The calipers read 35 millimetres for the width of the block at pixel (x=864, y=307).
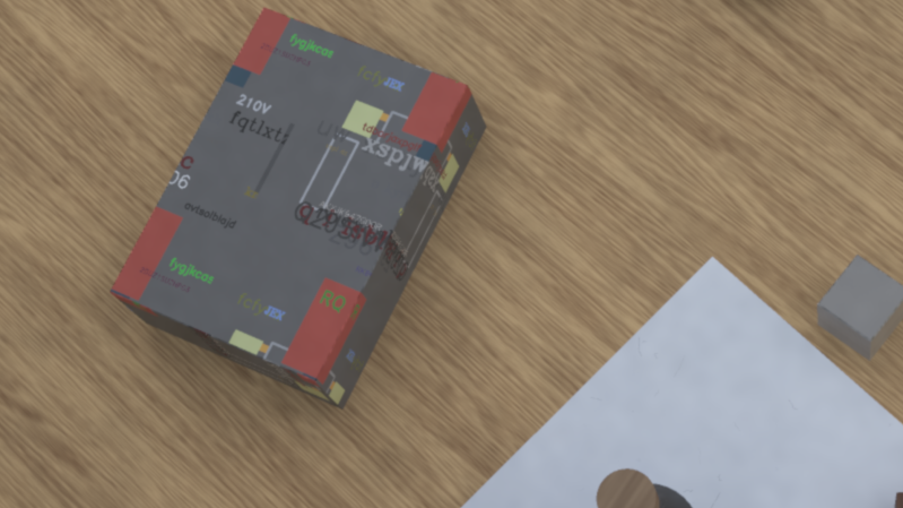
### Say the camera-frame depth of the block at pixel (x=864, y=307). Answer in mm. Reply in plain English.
The distance between the lens and the block at pixel (x=864, y=307) is 819 millimetres.

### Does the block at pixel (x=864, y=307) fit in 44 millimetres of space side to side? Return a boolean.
true

